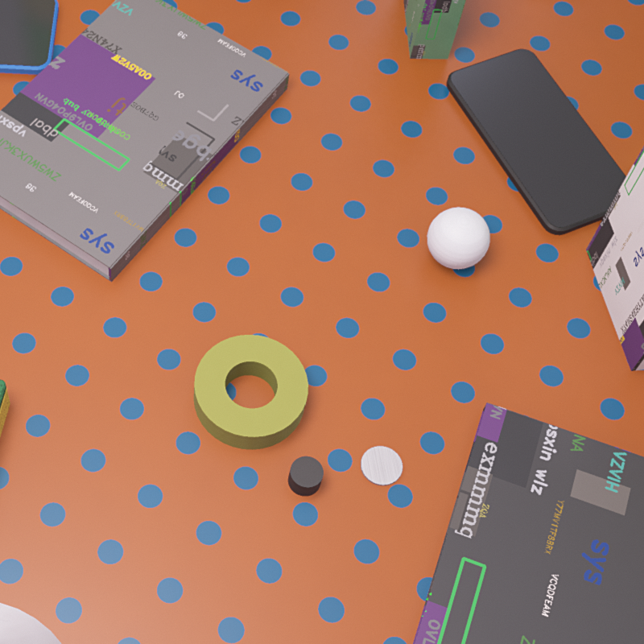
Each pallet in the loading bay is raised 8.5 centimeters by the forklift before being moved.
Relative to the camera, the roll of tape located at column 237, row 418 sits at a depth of 74 centimeters.
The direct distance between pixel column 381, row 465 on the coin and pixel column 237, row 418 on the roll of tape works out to 9 centimeters.
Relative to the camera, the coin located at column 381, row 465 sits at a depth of 75 centimeters.
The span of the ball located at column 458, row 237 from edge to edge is 4 centimeters.
